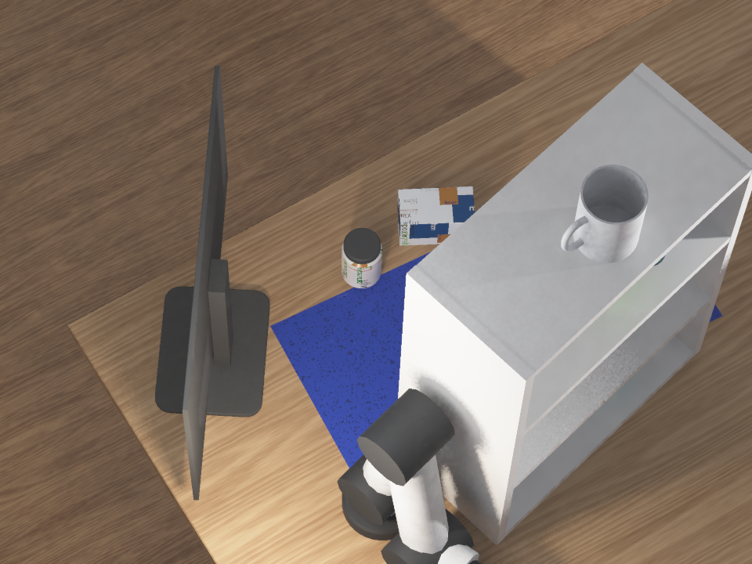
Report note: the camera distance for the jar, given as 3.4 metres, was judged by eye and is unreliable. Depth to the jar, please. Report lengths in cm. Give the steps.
True size ≈ 6.4 cm
Edges: (341, 258), (381, 258)
Size in pixels = 381 - 341 = 40 px
Focal length ≈ 2540 px
Distance from the camera = focal length * true size / size in pixels = 2540 * 6.4 / 40 = 406.4 cm
